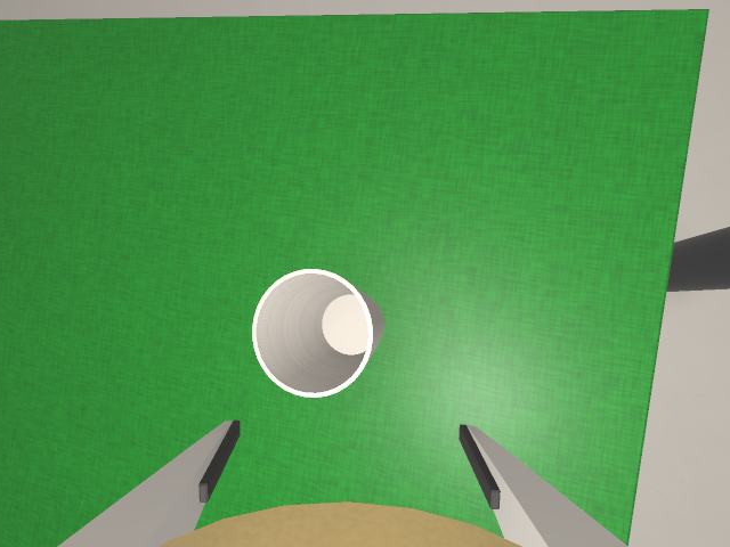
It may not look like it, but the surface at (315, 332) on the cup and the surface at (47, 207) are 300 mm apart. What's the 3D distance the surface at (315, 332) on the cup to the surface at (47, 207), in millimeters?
300 mm
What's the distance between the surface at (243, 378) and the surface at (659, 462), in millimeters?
~734 mm
